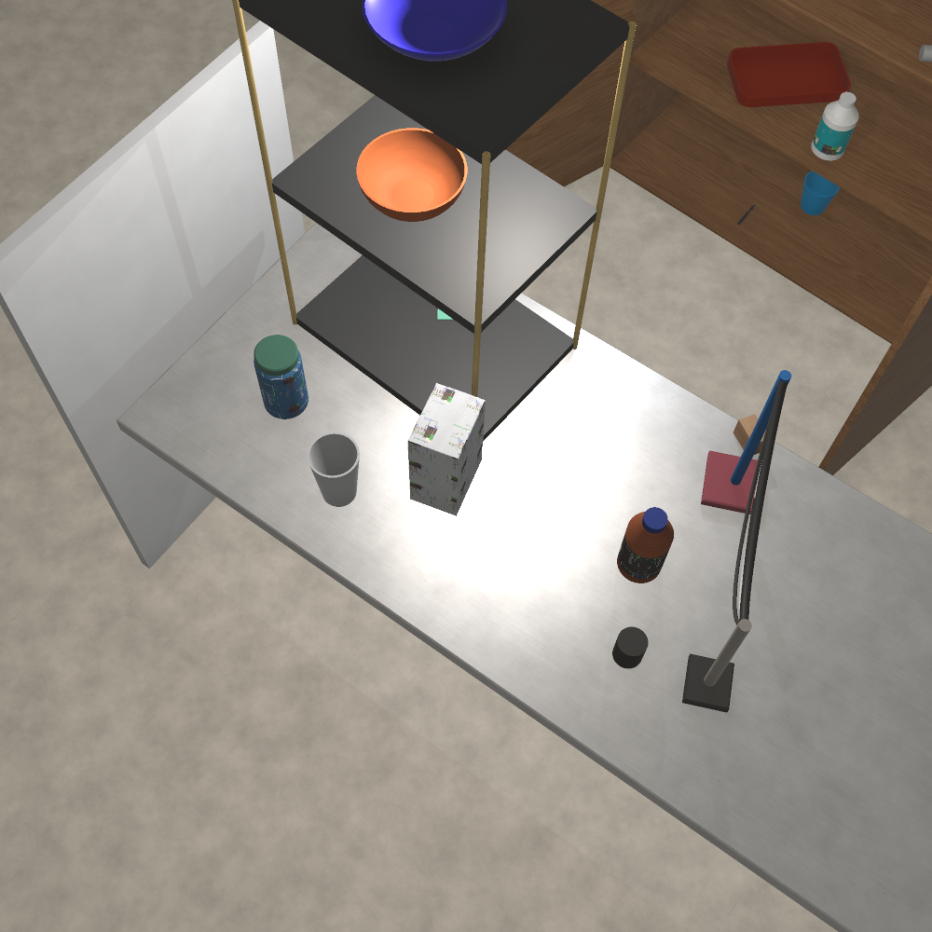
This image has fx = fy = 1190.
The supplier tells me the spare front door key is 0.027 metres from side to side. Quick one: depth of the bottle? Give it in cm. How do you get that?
Physical span ~ 5.7 cm
Edges: (623, 537), (668, 552)
Span in the image = sqrt((668 - 623)**2 + (552 - 537)**2) = 47 px
Distance from the camera = focal length * physical span / span in the image = 1190 * 5.7 / 47 = 144.3 cm
